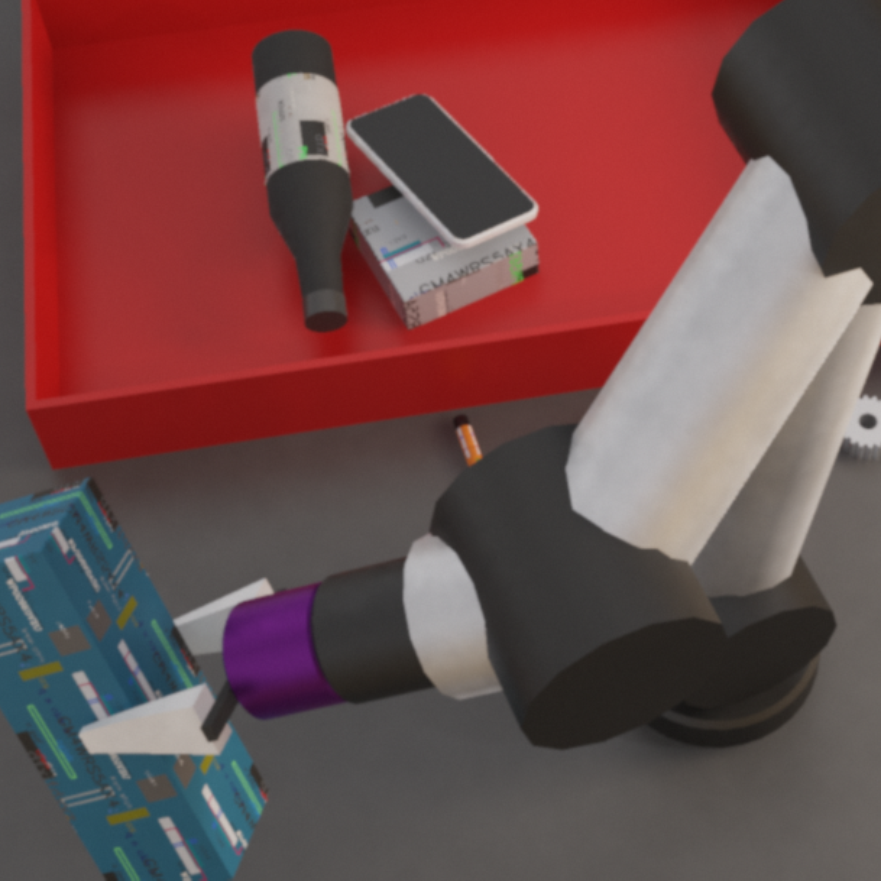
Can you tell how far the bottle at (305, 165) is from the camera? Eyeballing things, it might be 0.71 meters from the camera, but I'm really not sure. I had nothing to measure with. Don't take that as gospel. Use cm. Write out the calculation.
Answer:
True size ≈ 5.8 cm
Opposite edges: (267, 186), (349, 176)
Apparent size = √((349 − 267)² + (186 − 176)²) = 83 px
Focal length ≈ 2040 px
Depth = focal length × true size / apparent size = 2040 × 5.8 / 83 = 142.6 cm
